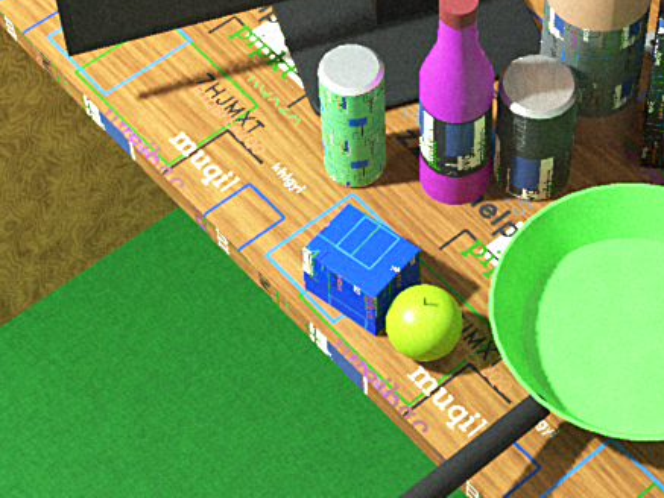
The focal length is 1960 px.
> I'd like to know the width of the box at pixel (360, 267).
Looks like 8 cm.
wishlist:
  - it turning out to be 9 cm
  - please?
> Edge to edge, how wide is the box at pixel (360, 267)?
I'd estimate 8 cm.
